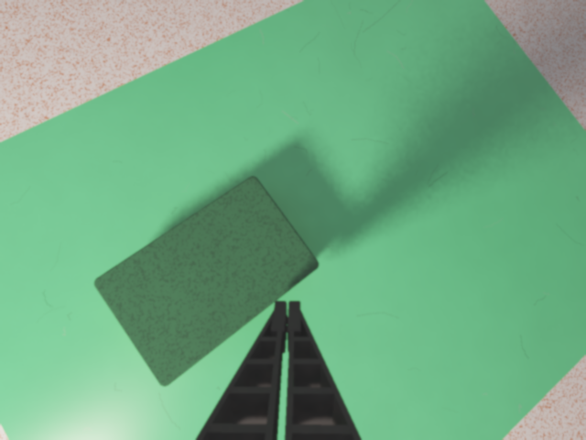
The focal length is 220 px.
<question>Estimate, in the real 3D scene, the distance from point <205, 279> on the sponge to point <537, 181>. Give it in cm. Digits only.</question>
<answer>25.5</answer>
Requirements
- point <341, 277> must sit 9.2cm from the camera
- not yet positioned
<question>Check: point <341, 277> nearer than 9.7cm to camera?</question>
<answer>no</answer>
